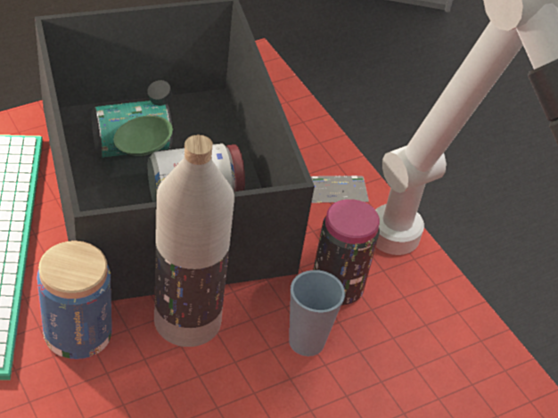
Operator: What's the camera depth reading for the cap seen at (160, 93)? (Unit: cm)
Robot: around 149.4 centimeters
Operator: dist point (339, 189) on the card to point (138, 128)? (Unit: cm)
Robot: around 30.7 centimeters
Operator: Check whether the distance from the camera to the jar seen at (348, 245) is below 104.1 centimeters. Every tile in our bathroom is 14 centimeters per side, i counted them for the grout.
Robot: nope
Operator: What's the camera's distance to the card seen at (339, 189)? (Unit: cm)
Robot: around 153.2 centimeters
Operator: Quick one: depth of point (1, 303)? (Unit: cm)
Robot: around 130.1 centimeters
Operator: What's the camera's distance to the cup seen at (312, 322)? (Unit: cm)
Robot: around 125.4 centimeters
